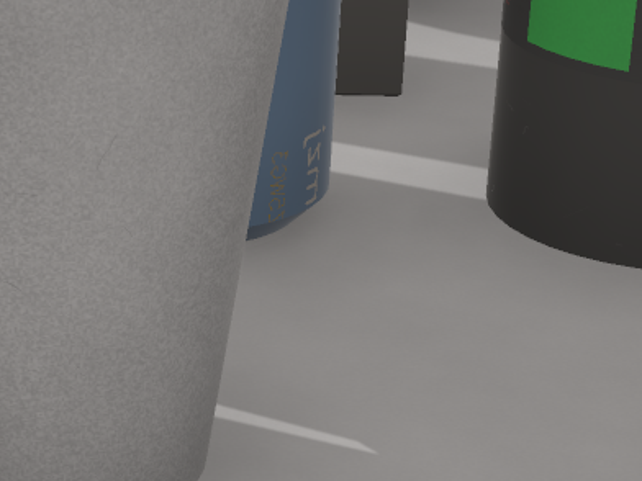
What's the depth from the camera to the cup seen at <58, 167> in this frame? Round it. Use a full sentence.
Relative to the camera, the cup seen at <58, 167> sits at a depth of 14 inches.
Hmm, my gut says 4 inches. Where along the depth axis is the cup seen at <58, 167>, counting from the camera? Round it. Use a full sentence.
The cup seen at <58, 167> has a depth from the camera of 14 inches.
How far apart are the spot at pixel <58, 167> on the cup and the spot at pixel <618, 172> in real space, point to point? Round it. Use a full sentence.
Going straight from the spot at pixel <58, 167> on the cup to the spot at pixel <618, 172> covers 7 inches.
